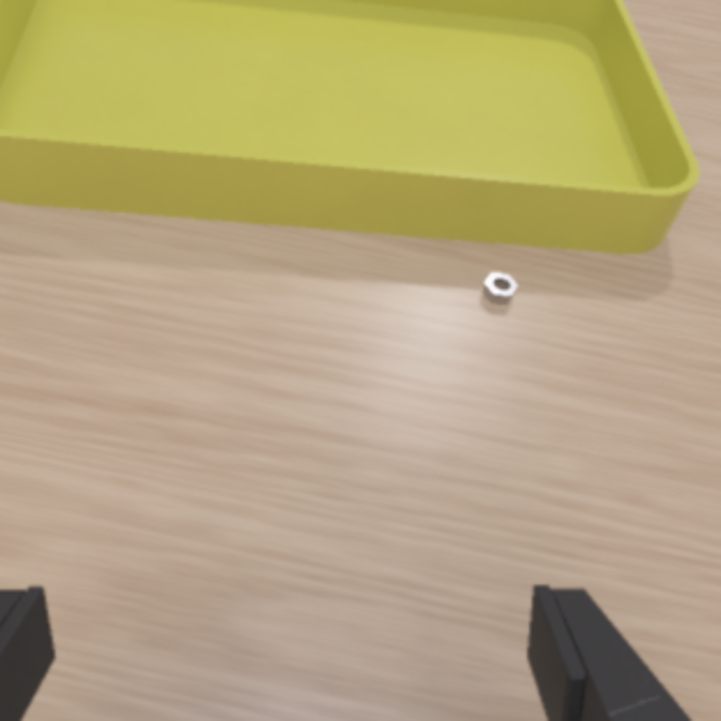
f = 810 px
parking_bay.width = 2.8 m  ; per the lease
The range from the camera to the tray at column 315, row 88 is 0.34 m.
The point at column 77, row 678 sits 0.18 m from the camera.
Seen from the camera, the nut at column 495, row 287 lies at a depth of 0.28 m.
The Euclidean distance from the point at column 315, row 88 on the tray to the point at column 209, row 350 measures 0.15 m.
